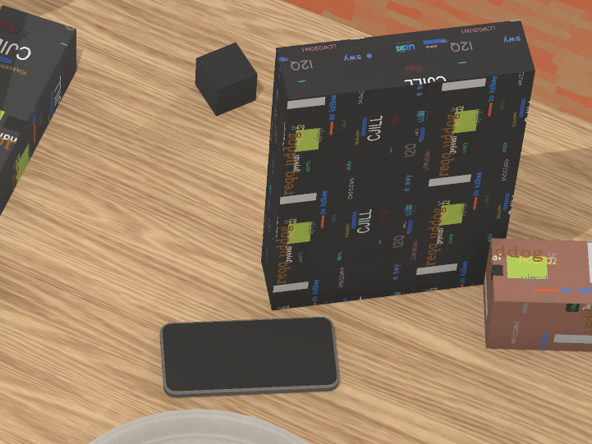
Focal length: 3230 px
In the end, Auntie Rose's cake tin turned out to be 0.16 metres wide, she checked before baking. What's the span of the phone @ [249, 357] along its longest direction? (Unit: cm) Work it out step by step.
Depth: about 259.0 cm
Endpoints: (161, 360), (336, 353)
Size in pixels = sqrt((336 - 161)^2 + (360 - 353)^2) = 175 px
Physical size = depth * size in pixels / focal length = 259.0 * 175 / 3230 = 14.0 cm
